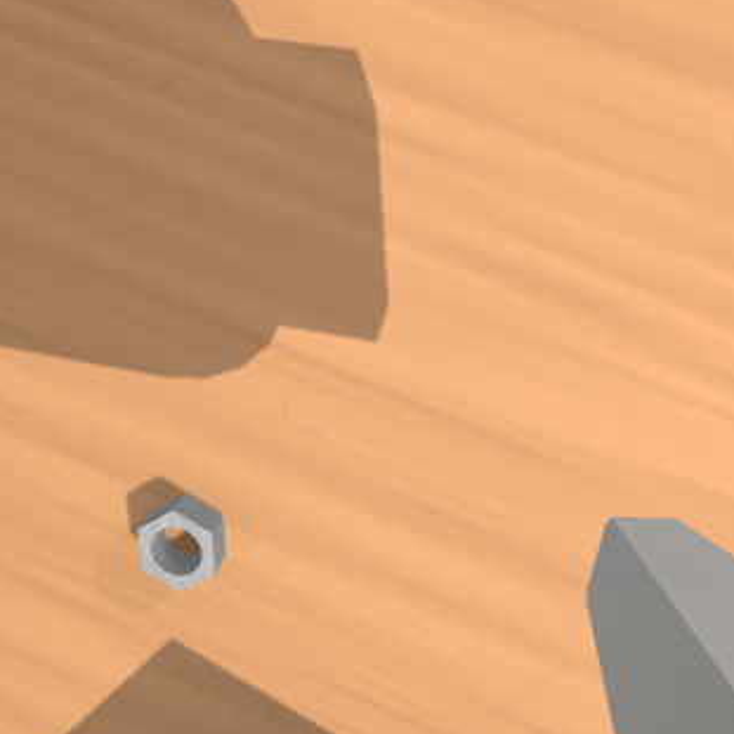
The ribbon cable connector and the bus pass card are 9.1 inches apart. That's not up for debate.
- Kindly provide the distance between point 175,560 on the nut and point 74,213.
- Approximately 2.4 inches.
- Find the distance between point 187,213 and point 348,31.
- Estimated: 1.5 inches.
